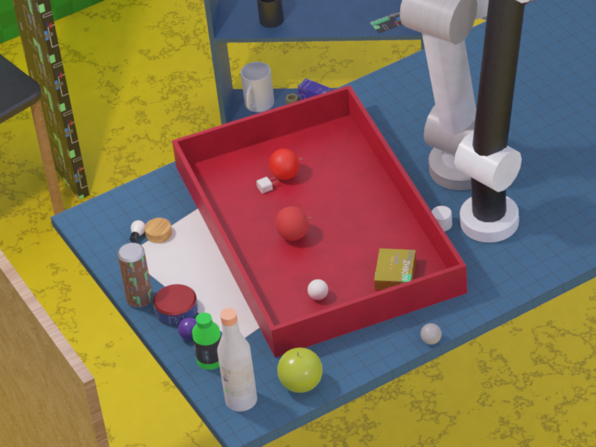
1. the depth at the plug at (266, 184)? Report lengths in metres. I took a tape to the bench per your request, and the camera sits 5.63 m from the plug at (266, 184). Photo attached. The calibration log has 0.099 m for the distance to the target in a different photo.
5.63 m.
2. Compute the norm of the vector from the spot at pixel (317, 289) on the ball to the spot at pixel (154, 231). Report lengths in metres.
0.51 m.
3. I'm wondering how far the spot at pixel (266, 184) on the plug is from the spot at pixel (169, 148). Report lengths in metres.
1.83 m.
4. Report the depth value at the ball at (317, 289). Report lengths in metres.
5.3 m.
